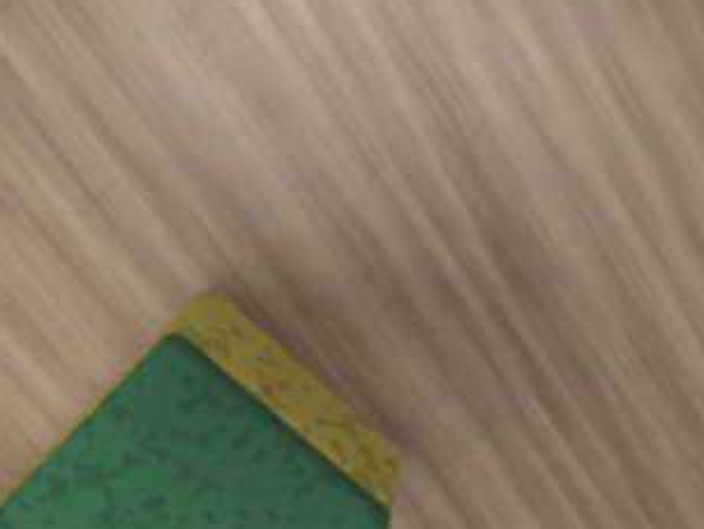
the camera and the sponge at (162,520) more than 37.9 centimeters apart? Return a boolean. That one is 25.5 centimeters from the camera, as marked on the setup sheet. False.
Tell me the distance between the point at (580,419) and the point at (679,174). Straight line: 7.6 centimeters.
